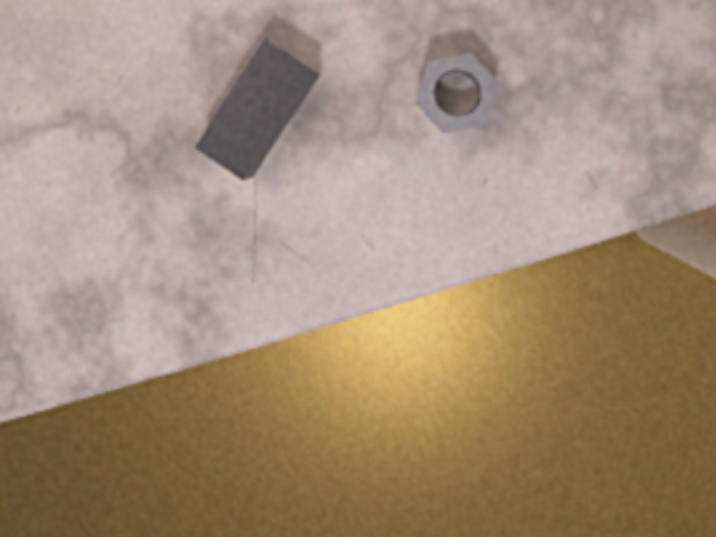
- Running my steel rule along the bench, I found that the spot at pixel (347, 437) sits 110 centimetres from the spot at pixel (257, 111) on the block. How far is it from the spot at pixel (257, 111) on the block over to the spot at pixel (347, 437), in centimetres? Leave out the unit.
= 110
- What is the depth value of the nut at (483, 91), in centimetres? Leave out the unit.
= 24
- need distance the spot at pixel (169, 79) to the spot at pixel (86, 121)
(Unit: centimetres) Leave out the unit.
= 4
